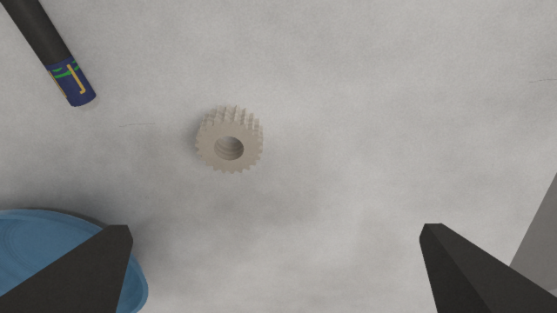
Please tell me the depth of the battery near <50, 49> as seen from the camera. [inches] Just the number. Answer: 4.8
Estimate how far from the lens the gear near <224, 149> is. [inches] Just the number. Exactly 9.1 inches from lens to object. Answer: 9.1
